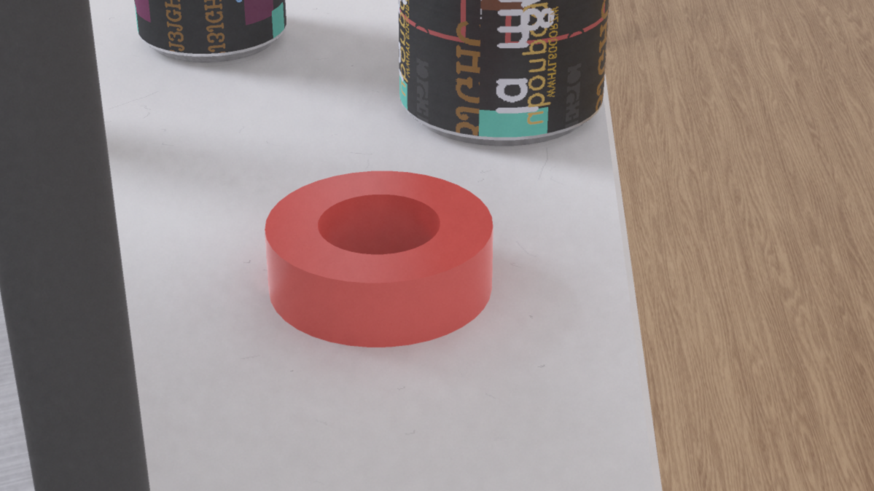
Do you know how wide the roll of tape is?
Around 5.7 cm, I'd say.
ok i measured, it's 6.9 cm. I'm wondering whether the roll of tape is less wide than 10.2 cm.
Yes
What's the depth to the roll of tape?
The camera is 46.3 cm from the roll of tape.
